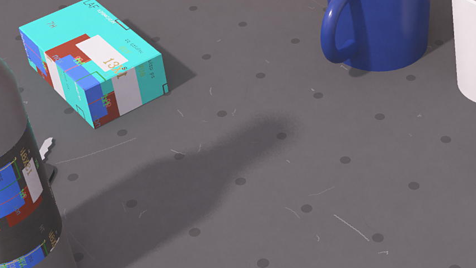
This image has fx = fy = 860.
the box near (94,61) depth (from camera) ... 58.7 cm
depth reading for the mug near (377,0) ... 58.4 cm
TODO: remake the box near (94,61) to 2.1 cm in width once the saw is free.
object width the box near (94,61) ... 6.7 cm
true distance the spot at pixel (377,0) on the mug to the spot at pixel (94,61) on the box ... 19.7 cm
